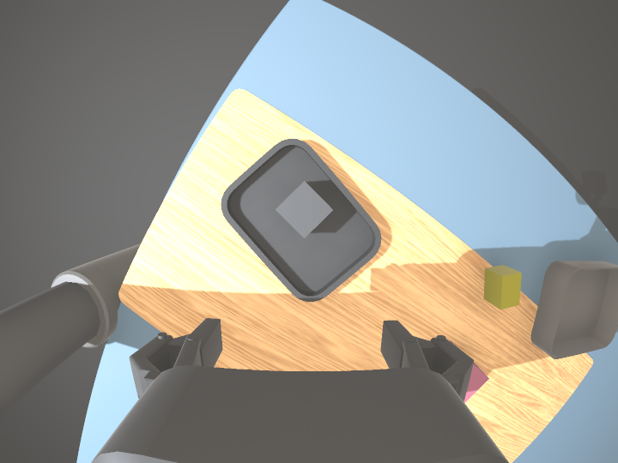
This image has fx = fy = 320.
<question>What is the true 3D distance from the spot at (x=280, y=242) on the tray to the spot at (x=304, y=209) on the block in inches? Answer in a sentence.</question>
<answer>A straight line from the spot at (x=280, y=242) on the tray to the spot at (x=304, y=209) on the block would be 1.9 inches long.</answer>
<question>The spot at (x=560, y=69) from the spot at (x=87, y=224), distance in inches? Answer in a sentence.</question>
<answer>The segment joining the spot at (x=560, y=69) and the spot at (x=87, y=224) has a length of 93.8 inches.</answer>
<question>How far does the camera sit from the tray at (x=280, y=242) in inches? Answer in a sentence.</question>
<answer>The depth at the tray at (x=280, y=242) is 11.2 inches.</answer>
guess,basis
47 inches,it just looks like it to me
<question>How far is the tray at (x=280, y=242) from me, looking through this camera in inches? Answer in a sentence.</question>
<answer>The depth at the tray at (x=280, y=242) is 11.2 inches.</answer>
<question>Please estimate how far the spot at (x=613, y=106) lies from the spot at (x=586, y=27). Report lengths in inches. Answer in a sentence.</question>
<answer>Going straight from the spot at (x=613, y=106) to the spot at (x=586, y=27) covers 19.4 inches.</answer>
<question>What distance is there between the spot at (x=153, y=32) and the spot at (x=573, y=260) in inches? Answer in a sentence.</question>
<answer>The distance from the spot at (x=153, y=32) to the spot at (x=573, y=260) is 61 inches.</answer>
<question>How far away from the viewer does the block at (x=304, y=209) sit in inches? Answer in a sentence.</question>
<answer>Along the camera's viewing axis, the block at (x=304, y=209) is 9.8 inches out.</answer>
